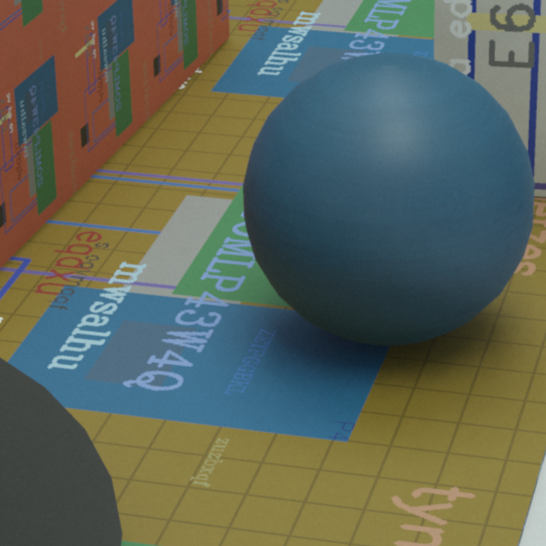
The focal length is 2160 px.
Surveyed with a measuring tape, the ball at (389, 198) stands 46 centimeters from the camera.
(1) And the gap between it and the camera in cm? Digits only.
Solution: 46
